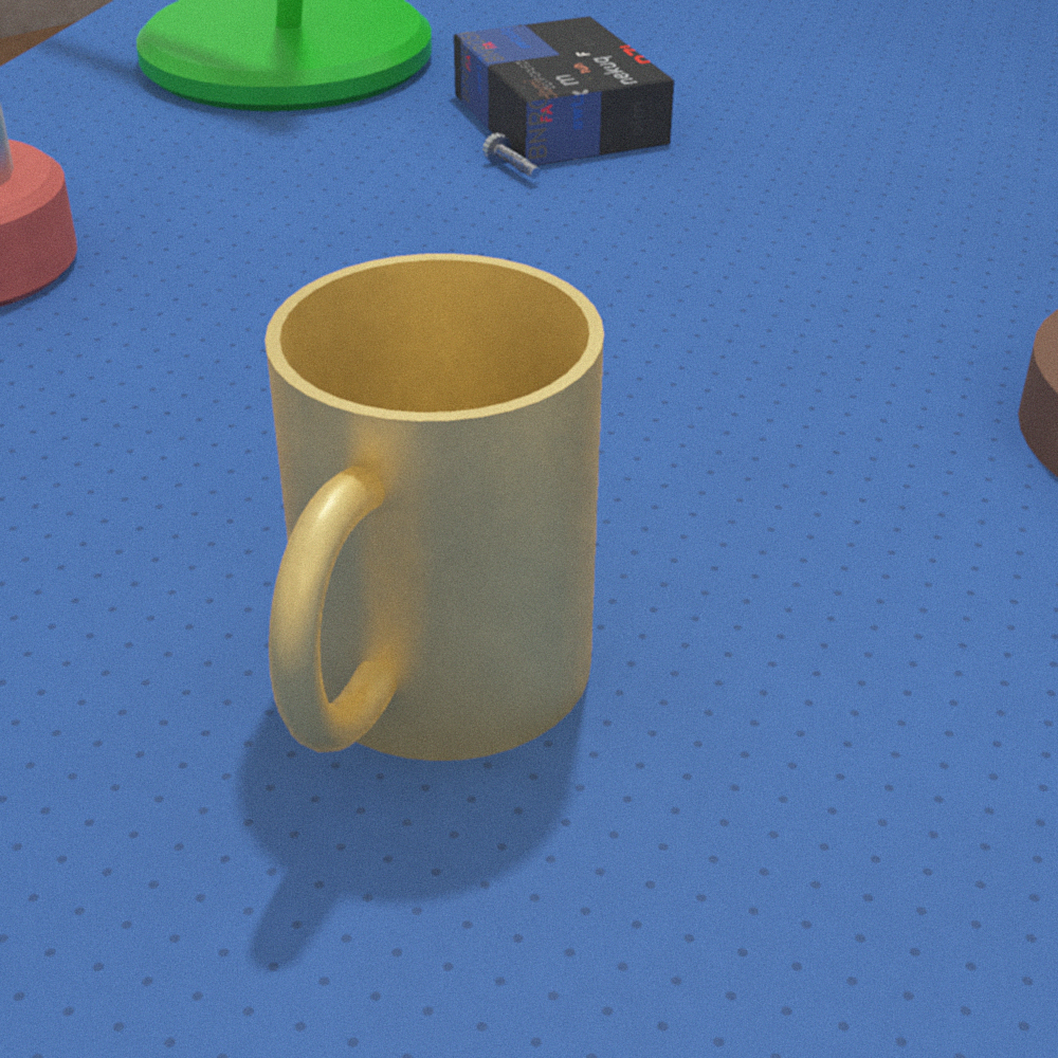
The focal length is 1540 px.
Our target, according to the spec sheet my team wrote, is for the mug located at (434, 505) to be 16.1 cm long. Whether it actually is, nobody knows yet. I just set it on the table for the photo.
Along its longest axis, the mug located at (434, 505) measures 11.7 cm.
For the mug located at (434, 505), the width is 6.9 cm.
